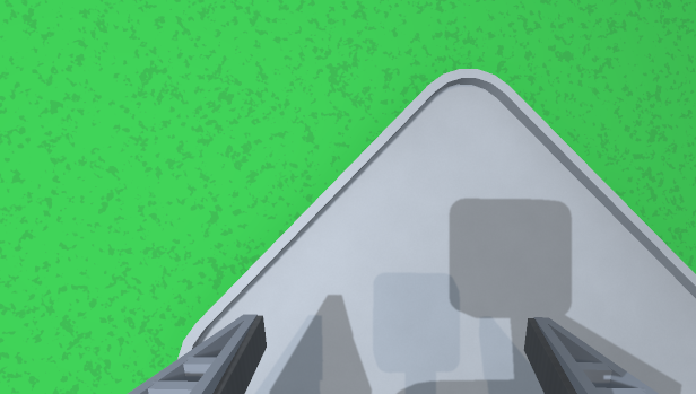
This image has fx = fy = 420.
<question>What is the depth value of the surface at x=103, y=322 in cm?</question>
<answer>Depth: 21.5 centimetres.</answer>
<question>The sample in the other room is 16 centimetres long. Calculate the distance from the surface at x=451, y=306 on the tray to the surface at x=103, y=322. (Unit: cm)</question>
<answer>~17.6 centimetres</answer>
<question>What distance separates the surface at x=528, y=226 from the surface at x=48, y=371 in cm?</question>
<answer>It comes to 25.4 centimetres.</answer>
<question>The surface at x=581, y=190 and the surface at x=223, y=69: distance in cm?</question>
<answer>I'd say 20.5 centimetres.</answer>
